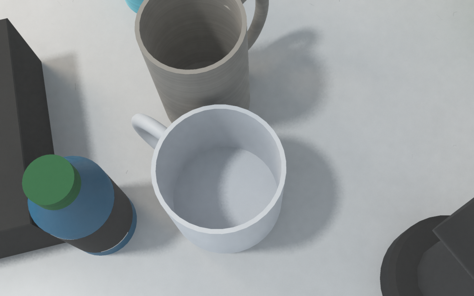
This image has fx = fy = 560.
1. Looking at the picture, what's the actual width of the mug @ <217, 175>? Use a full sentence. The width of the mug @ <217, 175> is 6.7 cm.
The span of the mug @ <217, 175> from edge to edge is 6.7 cm.
